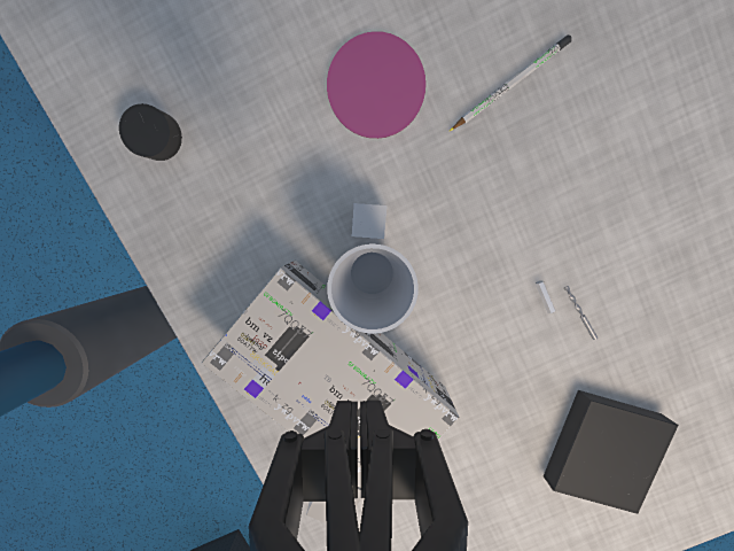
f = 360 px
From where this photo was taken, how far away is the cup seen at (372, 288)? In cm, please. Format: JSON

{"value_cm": 34.7}

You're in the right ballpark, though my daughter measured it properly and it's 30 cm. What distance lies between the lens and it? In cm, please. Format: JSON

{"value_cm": 30}

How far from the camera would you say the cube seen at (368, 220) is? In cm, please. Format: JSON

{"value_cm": 27}

